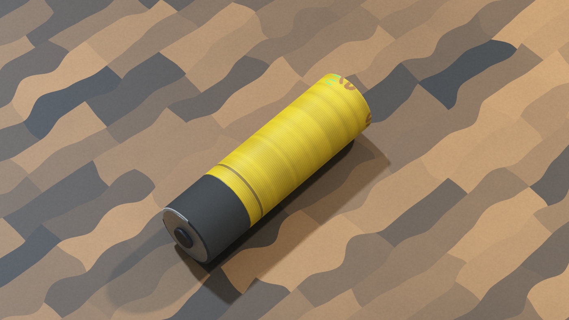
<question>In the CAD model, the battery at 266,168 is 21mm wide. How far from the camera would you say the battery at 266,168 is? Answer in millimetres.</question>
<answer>It's 475mm away.</answer>
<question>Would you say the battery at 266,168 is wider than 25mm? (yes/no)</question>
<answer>no</answer>
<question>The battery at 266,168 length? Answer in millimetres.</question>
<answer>75mm end to end.</answer>
